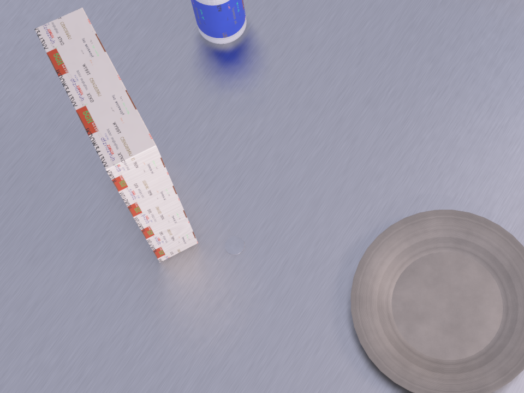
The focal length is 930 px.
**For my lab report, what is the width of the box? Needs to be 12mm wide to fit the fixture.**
approx. 54mm

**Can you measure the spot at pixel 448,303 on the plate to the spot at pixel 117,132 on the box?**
approx. 473mm

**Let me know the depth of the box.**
approx. 924mm

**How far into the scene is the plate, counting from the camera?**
approx. 1168mm

